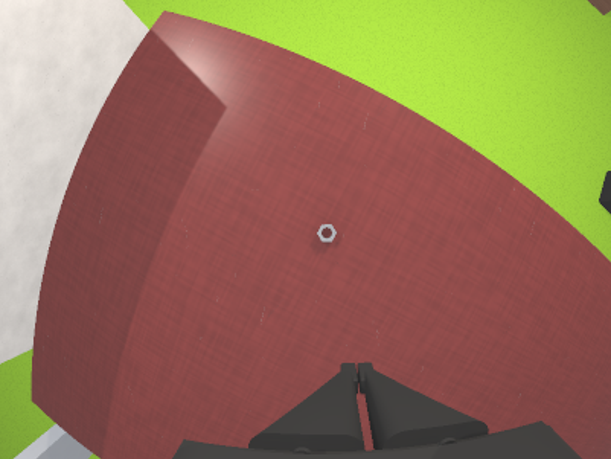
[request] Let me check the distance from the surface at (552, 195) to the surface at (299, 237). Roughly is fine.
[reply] 135 cm
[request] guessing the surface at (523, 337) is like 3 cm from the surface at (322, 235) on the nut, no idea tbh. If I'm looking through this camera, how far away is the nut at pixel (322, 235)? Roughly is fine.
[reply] The camera is 36 cm from the nut at pixel (322, 235).
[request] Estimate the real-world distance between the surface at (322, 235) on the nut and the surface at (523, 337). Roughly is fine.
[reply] 32 cm or so.
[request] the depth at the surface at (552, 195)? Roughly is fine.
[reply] I'd say 111 cm.
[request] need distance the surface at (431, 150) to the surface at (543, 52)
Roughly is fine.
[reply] Estimated: 150 cm.
